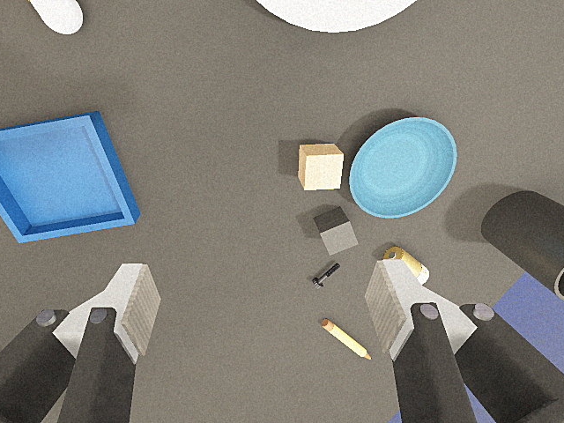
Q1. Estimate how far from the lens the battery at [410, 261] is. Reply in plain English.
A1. 0.35 m.

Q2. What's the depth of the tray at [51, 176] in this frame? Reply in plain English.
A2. About 0.266 m.

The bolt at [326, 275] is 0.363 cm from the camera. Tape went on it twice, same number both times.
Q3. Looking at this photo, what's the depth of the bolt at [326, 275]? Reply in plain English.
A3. Roughly 0.363 m. The 0.363 cm figure must have the wrong number or unit.

